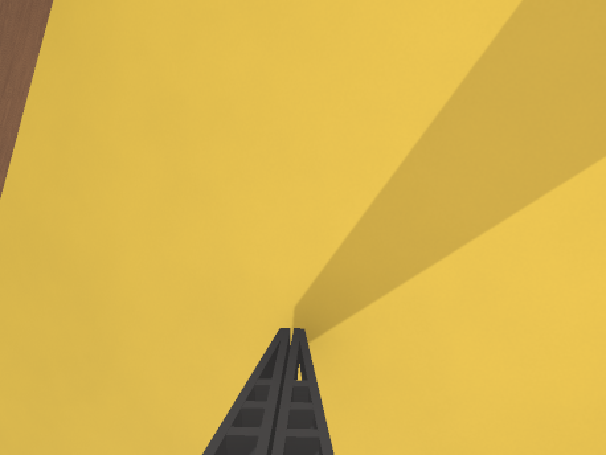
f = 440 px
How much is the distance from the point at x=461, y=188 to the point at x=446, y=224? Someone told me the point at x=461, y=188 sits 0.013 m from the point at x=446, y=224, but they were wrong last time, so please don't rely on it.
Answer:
0.01 m or so.
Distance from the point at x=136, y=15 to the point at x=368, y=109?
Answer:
It comes to 0.081 m.
